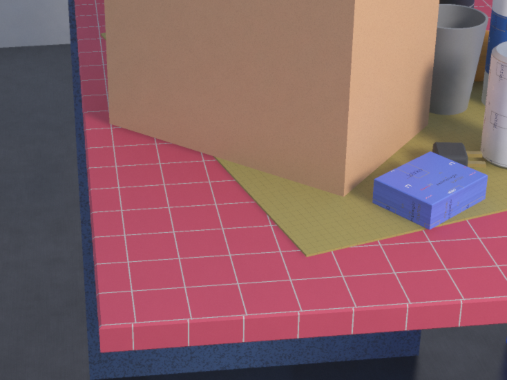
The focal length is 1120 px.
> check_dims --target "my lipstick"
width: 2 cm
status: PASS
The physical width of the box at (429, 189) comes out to 8.5 cm.
